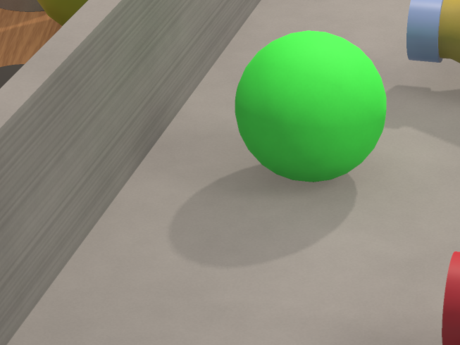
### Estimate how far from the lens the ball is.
around 61.1 centimeters

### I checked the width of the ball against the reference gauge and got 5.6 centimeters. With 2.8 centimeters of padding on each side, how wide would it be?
11.2 centimeters

